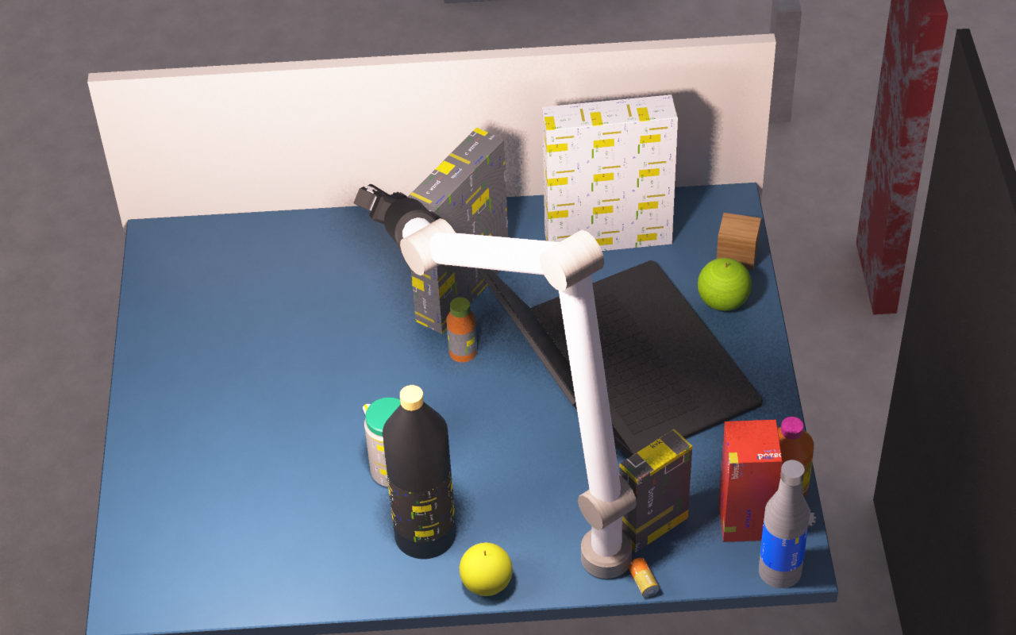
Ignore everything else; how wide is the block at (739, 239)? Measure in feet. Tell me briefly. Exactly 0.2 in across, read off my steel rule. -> 0.2 in can't be right. It looks like about 0.2 feet.
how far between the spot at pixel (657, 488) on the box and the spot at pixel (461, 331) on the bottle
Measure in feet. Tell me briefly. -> roughly 1.4 feet
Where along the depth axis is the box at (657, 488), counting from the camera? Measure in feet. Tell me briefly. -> The box at (657, 488) sits about 9 feet away.
